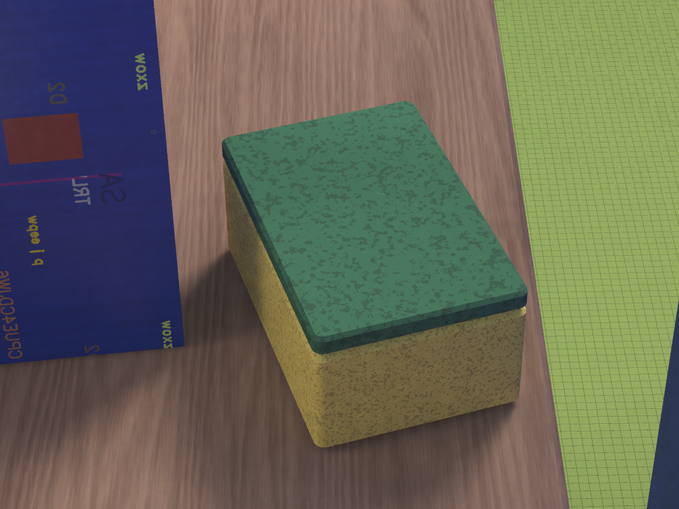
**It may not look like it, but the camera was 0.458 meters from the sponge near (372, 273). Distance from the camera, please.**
0.458 meters from the camera.

